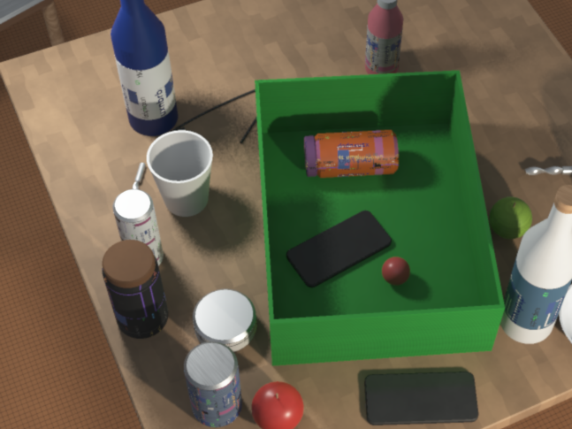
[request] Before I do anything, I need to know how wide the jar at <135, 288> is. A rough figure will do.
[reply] About 7 centimeters.
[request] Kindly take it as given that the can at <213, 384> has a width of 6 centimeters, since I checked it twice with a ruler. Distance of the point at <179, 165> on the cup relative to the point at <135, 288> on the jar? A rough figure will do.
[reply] About 27 centimeters.
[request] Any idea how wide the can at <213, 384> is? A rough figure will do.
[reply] 6 centimeters.
